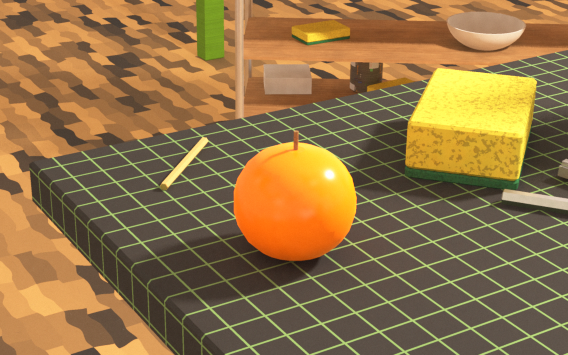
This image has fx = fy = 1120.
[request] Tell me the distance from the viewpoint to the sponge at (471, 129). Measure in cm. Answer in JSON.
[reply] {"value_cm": 66.9}
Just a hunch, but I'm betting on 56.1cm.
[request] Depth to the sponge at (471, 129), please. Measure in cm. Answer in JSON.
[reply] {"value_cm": 66.9}
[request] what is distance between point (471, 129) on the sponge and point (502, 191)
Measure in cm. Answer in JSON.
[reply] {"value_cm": 4.3}
